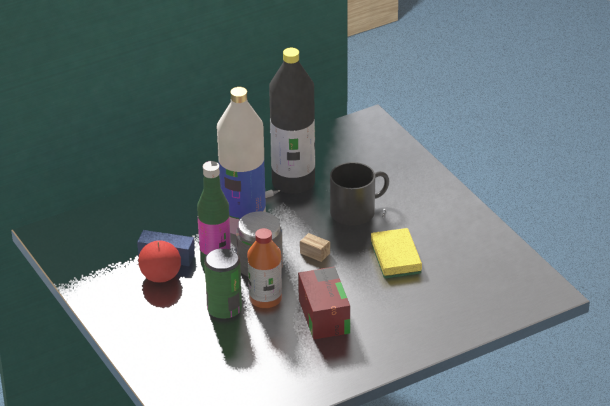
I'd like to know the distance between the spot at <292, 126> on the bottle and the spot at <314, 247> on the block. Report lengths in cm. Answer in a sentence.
The direct distance between the spot at <292, 126> on the bottle and the spot at <314, 247> on the block works out to 26 cm.
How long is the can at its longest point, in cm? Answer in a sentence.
The true length of the can, not its pixel size, is 13 cm.
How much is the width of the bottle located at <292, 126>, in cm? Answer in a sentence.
The width across the bottle located at <292, 126> works out to 9 cm.
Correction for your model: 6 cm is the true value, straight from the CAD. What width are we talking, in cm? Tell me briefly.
Measured across, the bottle located at <292, 126> comes to 6 cm.
